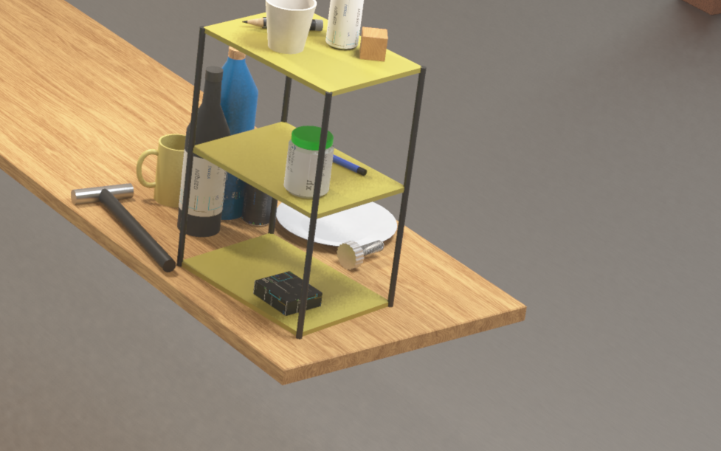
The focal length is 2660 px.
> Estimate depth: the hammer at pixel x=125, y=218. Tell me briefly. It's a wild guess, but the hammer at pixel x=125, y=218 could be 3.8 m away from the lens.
Close to 4.61 m.
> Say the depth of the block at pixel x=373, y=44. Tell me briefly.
4.27 m, roughly.
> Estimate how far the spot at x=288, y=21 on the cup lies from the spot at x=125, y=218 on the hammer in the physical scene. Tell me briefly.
Somewhere around 0.57 m.
